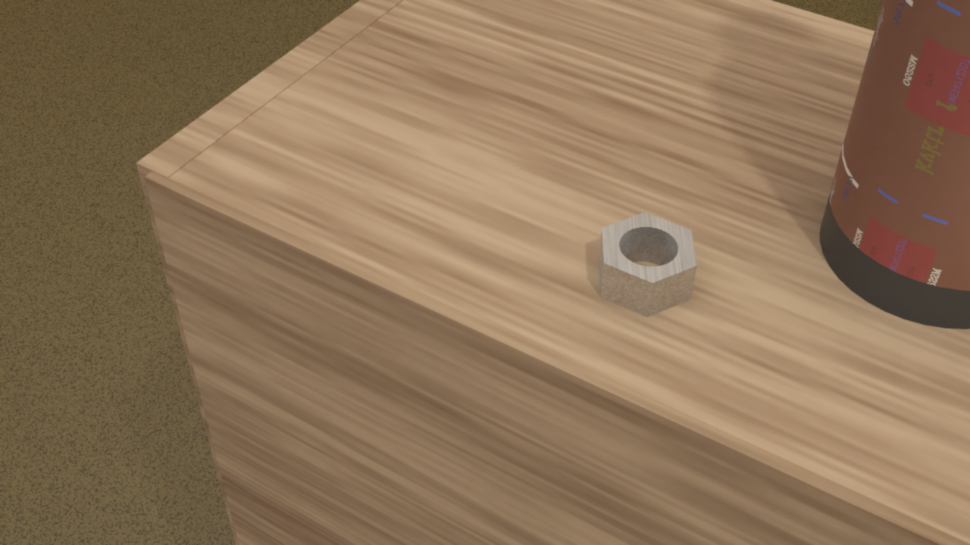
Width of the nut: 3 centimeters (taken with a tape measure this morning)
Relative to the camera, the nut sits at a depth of 37 centimeters.
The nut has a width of 3 centimeters.
